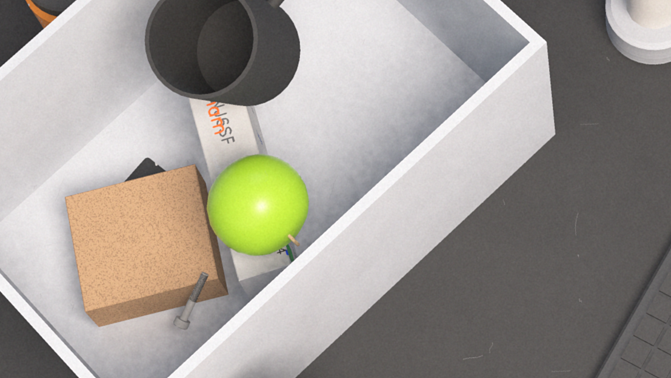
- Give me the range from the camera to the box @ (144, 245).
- The box @ (144, 245) sits about 1.46 m away.
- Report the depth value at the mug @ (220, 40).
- It's about 1.44 m away.
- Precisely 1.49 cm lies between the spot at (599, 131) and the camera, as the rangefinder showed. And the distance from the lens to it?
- 1.49 cm can't be right. It looks like about 1.49 m.
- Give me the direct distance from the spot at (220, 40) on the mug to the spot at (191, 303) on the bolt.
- It comes to 0.19 m.
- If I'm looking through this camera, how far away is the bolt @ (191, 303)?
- Somewhere near 1.44 m.
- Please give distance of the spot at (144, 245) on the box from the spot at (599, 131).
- 0.35 m or so.
